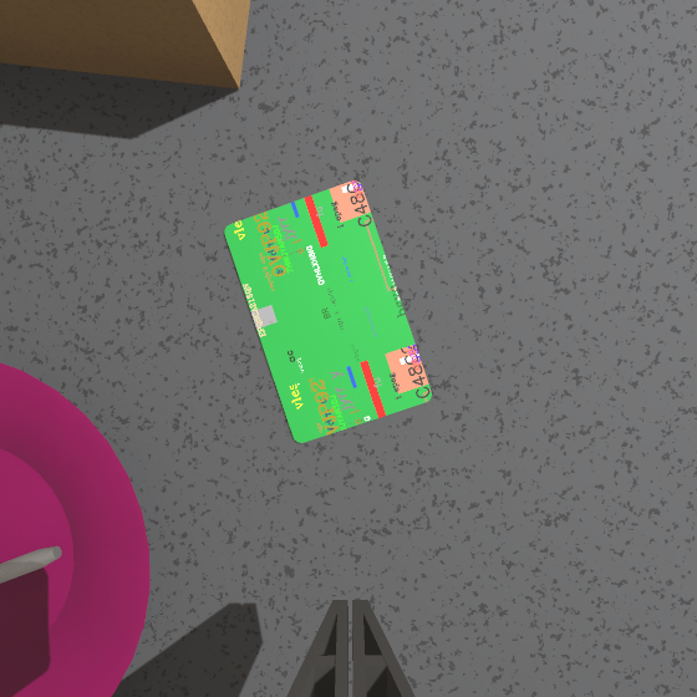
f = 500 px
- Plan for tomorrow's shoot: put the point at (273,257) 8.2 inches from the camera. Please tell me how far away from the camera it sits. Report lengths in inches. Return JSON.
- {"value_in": 7.3}
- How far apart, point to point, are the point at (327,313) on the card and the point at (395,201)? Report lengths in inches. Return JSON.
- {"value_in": 1.9}
